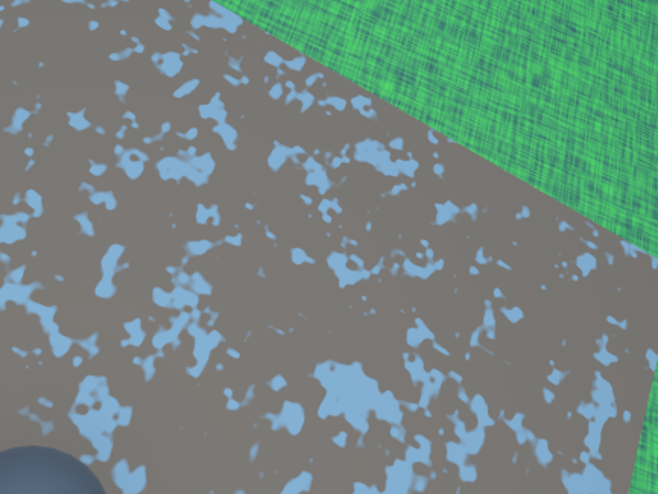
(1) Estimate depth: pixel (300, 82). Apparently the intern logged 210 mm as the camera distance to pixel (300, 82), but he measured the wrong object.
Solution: ~272 mm
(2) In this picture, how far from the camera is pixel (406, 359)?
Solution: ~246 mm
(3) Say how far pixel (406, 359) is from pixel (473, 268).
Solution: ~42 mm
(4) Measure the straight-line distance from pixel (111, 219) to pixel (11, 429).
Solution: ~66 mm
